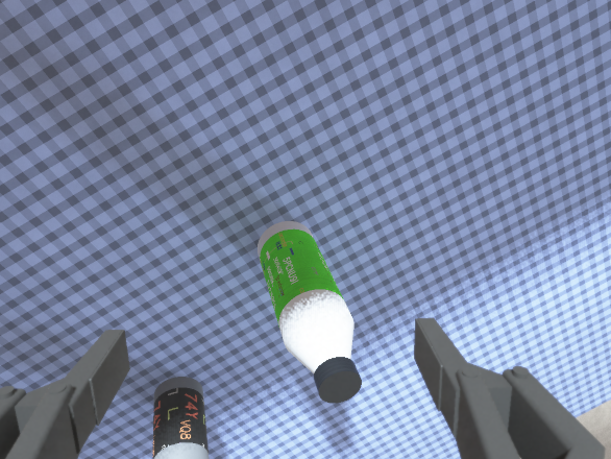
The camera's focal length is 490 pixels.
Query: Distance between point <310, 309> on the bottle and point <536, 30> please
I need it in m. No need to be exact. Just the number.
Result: 0.31
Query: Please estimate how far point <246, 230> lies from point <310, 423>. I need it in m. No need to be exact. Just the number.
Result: 0.3
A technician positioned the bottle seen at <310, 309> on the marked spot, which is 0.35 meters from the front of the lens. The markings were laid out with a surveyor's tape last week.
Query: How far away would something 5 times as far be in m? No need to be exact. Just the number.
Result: 1.75
